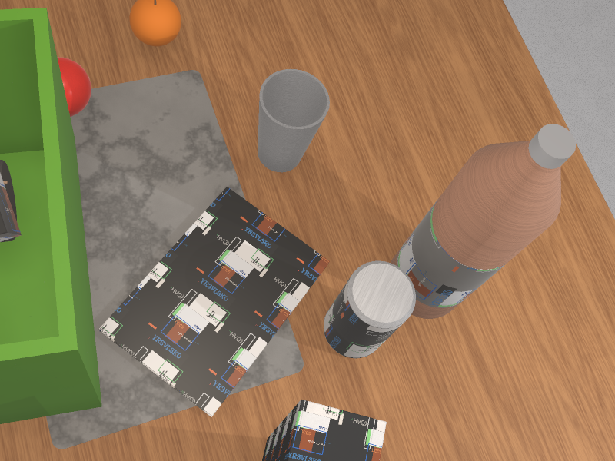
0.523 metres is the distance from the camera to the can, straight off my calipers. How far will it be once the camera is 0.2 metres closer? 0.323 metres
